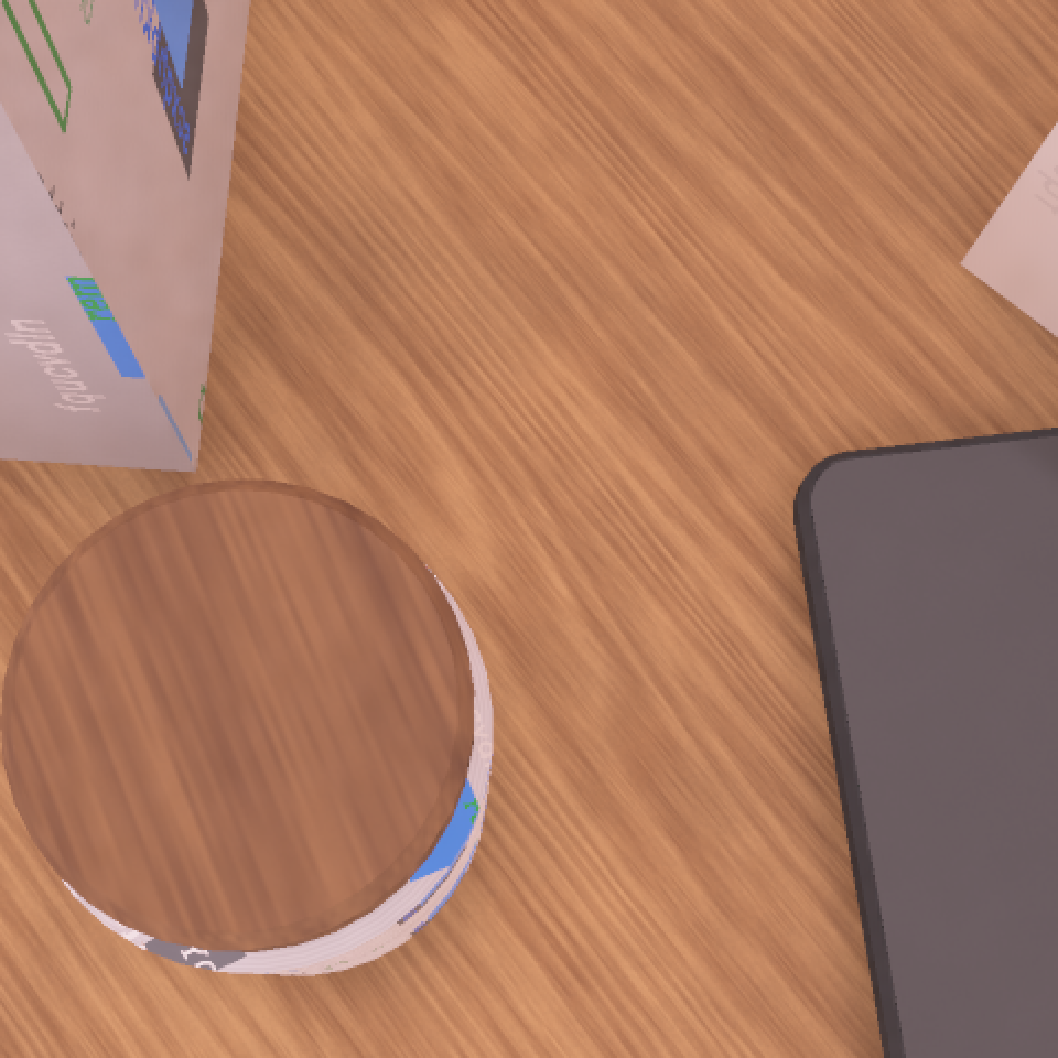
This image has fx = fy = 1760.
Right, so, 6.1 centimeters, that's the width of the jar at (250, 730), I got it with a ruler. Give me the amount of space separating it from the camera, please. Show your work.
Actual size = 6.1 cm (from the question)
Edge pixels: (0, 713), (489, 740)
Size in the image = √((489 - 0)² + (740 - 713)²) = 490 px
Distance from the camera = focal length · actual size / size in the image = 1760 · 6.1 / 490 = 21.9 cm
